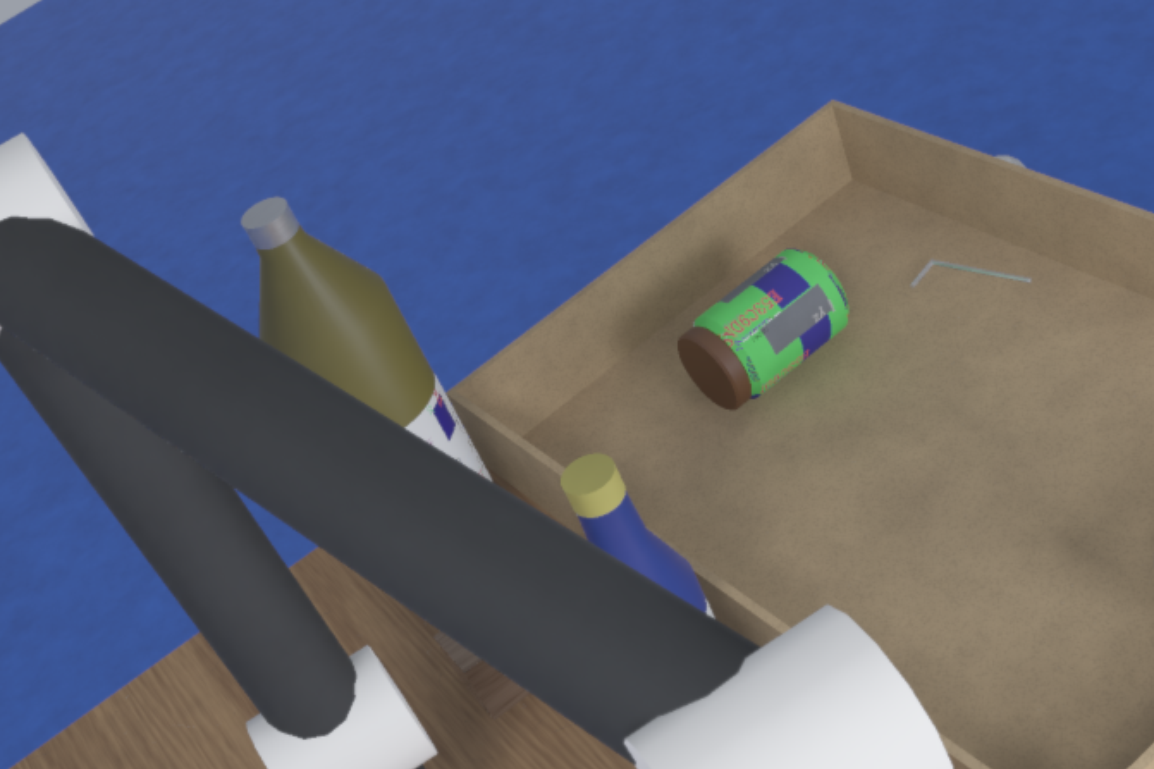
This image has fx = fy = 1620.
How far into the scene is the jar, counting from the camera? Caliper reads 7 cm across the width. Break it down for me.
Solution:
True span = 7.0 cm (from the question)
Edges: (733, 289), (795, 367)
Apparent span = √((795 - 733)² + (367 - 289)²) = 100 px
Distance = focal length × true span / apparent span = 1620 × 7.0 / 100 = 113.4 cm
